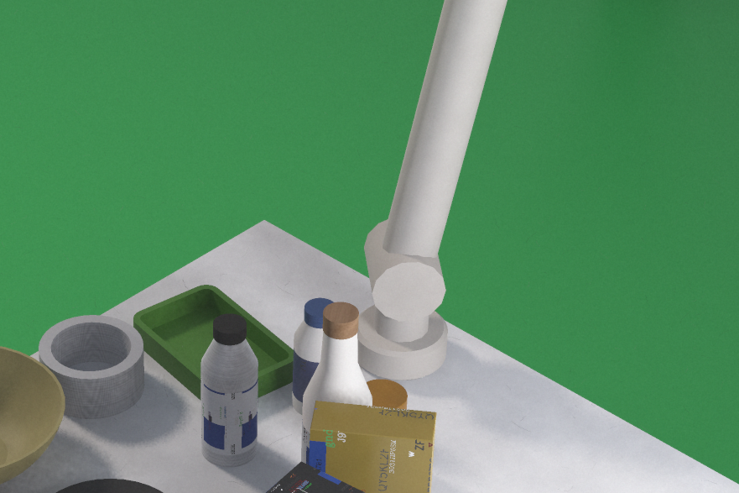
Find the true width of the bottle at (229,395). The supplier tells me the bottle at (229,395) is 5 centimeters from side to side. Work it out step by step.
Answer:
Actual span: about 5.0 cm, as given
No estimate is needed, so the answer is 5.0 cm.
